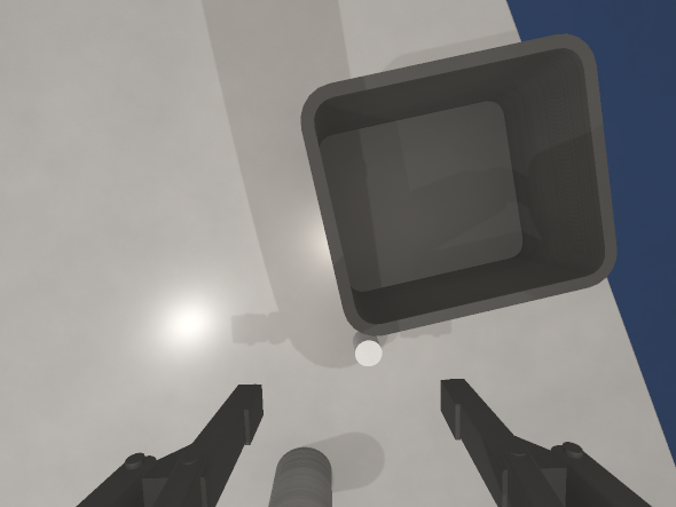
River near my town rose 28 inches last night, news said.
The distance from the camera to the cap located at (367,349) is 8 inches.
